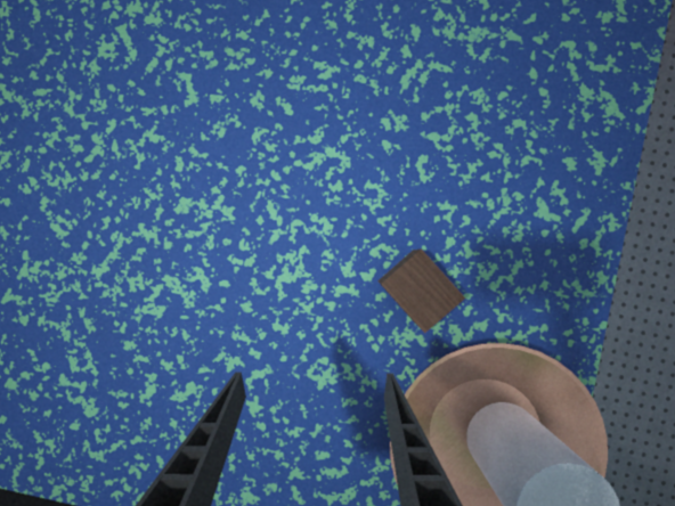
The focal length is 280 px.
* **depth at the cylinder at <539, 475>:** 15 cm.
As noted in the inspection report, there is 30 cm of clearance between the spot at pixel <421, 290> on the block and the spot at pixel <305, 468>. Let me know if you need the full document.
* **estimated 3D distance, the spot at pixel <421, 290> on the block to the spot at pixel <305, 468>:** 30 cm.
